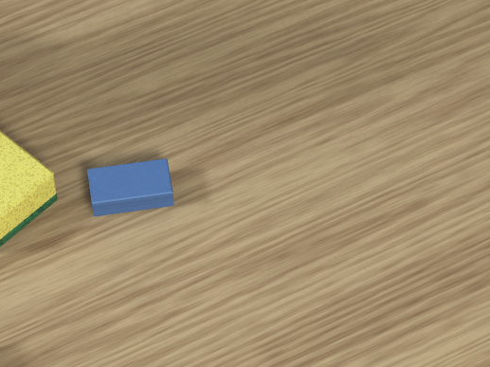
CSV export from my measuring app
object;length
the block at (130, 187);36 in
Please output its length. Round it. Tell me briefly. 36 in can't be right. It looks like about 2 in.
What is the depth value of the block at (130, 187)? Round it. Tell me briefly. Maybe 45 in.
